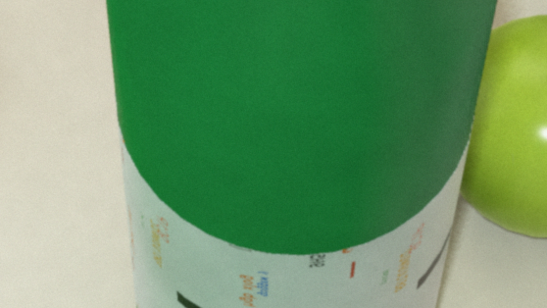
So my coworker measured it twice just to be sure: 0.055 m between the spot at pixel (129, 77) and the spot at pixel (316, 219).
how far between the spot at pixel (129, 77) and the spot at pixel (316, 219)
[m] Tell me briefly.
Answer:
It comes to 0.055 m.
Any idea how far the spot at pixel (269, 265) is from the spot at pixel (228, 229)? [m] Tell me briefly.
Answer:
It comes to 0.018 m.
